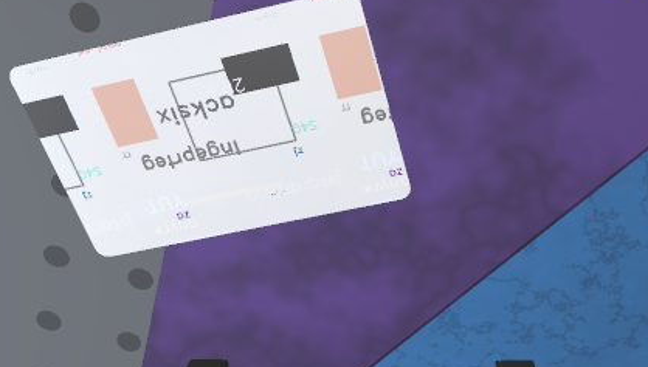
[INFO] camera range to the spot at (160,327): 21cm.
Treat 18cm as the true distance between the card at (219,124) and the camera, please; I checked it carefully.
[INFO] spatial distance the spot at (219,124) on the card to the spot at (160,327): 7cm.
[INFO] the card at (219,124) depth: 18cm.
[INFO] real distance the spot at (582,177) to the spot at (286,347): 10cm.
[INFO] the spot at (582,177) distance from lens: 17cm.
